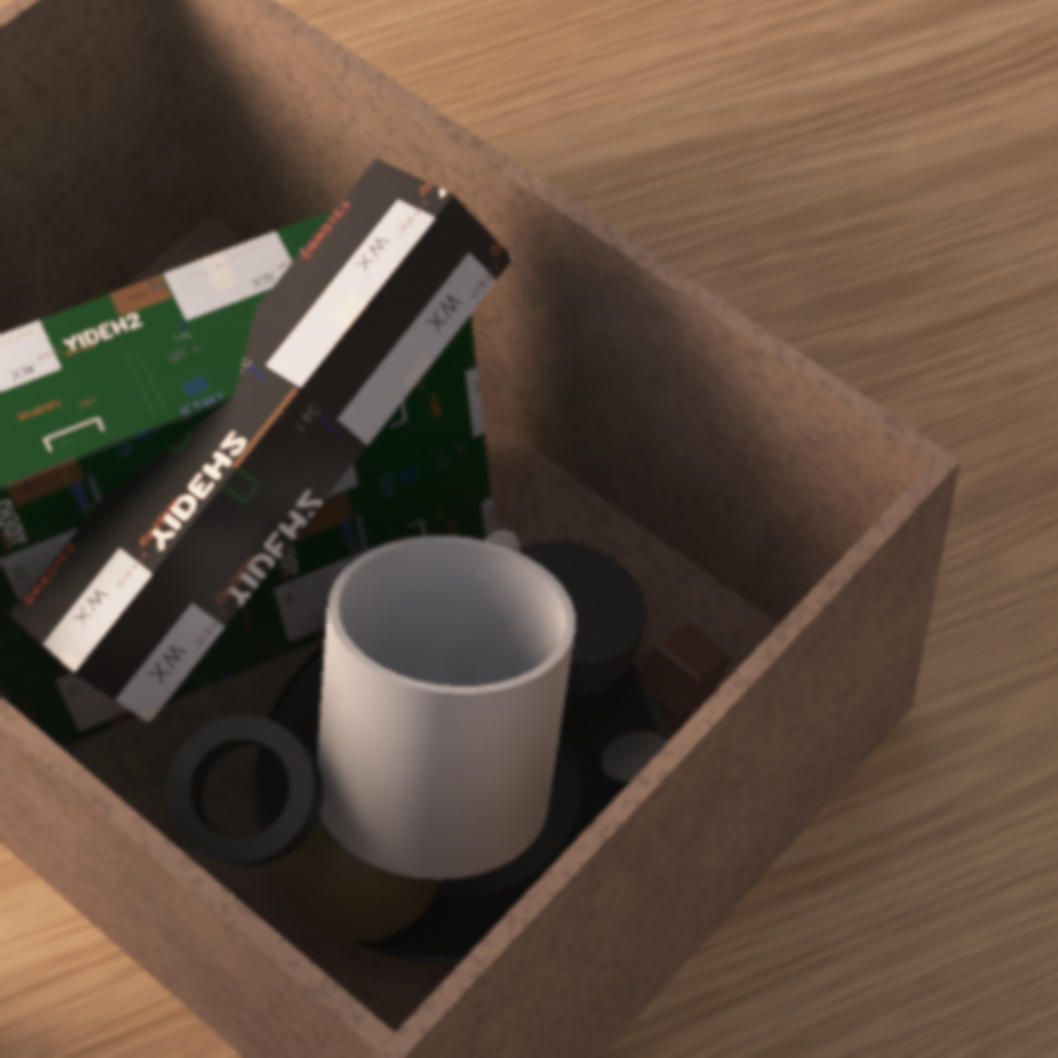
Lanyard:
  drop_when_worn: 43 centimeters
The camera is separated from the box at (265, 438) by 74.3 centimeters.
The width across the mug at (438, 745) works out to 7.6 centimeters.
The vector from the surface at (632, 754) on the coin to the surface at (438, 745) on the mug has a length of 13.6 centimeters.
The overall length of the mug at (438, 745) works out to 11 centimeters.
